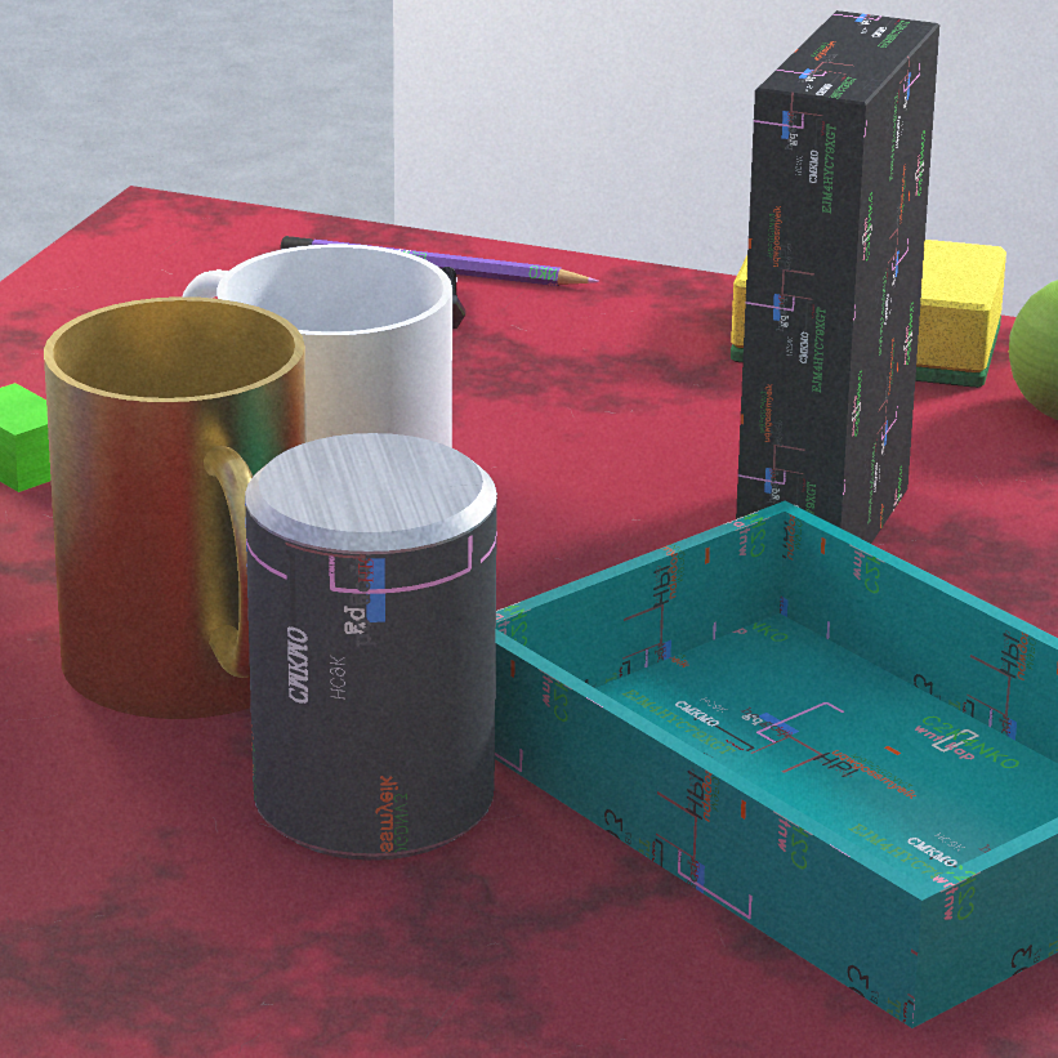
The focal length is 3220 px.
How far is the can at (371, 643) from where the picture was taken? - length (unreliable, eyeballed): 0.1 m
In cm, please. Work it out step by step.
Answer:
Real size ≈ 12.7 cm
Opposite edges: (371, 433), (371, 860)
Size in pixels = 860 - 433 = 427 px
Depth = focal length × real size / size in pixels = 3220 × 12.7 / 427 = 95.8 cm
